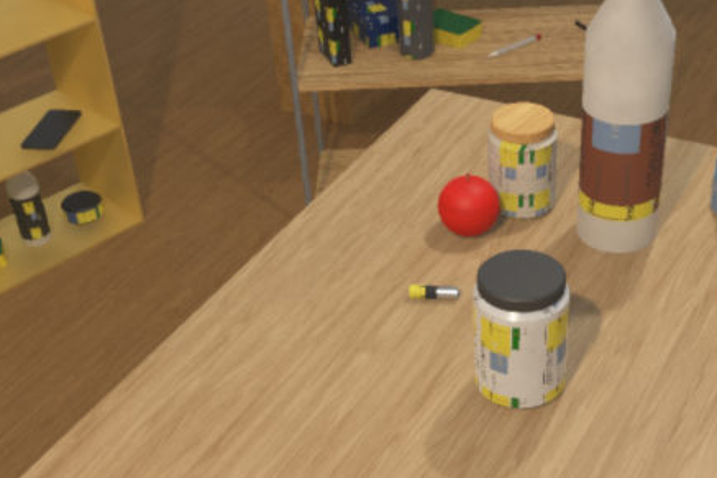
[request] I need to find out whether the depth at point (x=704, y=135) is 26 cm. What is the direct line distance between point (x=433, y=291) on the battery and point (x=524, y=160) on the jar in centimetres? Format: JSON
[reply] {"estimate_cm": 19}
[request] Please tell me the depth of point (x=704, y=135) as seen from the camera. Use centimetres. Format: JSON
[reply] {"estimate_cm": 268}
